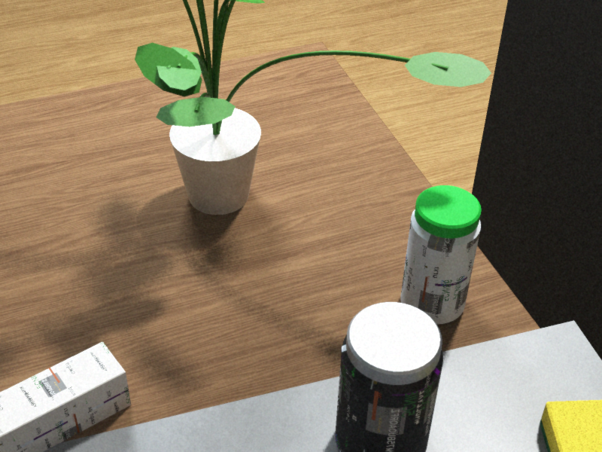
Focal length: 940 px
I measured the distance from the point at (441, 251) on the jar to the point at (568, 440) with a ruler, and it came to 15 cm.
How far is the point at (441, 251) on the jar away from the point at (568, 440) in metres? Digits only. 0.15
